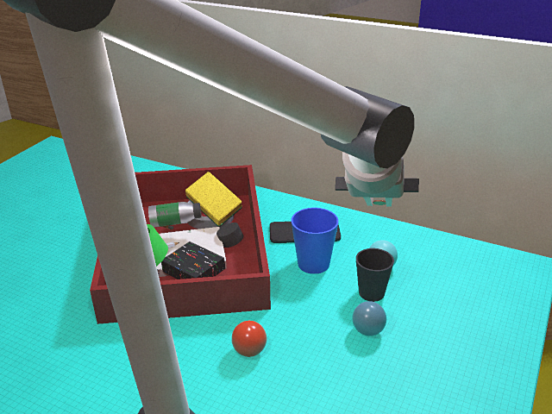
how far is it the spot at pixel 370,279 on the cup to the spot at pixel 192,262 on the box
Around 32.1 cm, point to point.
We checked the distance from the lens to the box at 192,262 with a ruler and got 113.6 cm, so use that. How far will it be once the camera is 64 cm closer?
That comes to 49.6 cm.
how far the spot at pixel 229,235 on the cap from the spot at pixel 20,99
289.1 cm
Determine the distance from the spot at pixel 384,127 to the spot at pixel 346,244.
I get 73.5 cm.
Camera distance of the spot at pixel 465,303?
110.7 cm from the camera.
